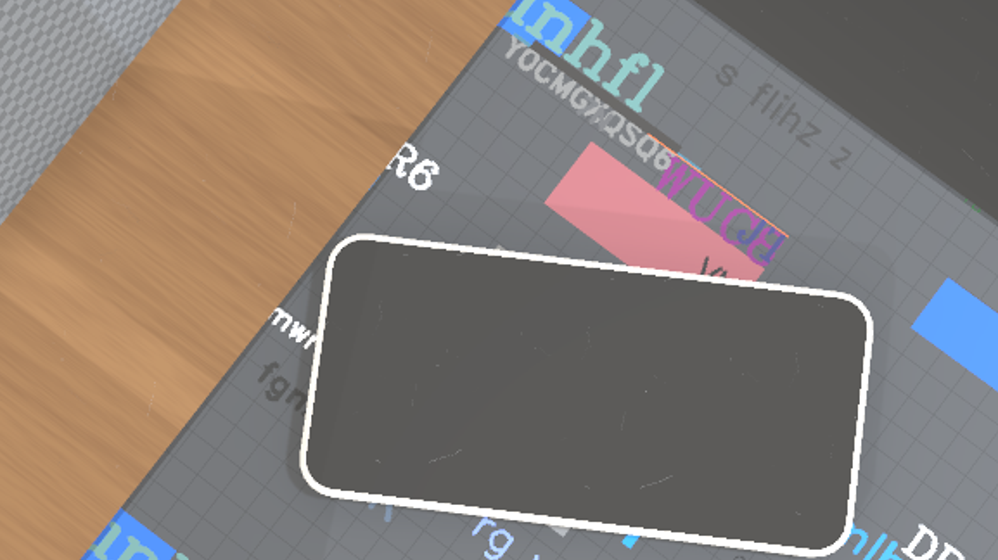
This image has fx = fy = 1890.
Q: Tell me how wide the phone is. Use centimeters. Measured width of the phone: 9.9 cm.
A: 9.9 cm
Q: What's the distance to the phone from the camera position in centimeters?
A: About 70.4 cm
